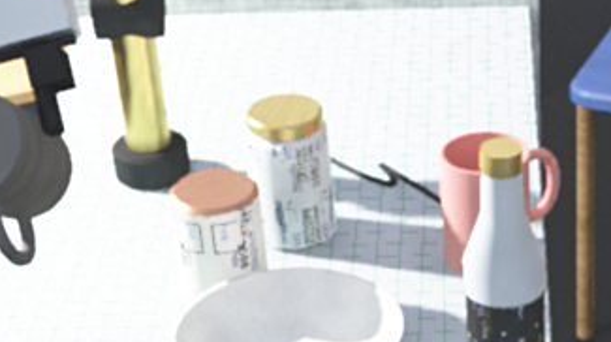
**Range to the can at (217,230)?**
147 centimeters.

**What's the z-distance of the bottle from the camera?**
133 centimeters.

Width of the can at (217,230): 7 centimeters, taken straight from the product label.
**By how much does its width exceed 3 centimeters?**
4 centimeters.

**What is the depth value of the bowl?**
143 centimeters.

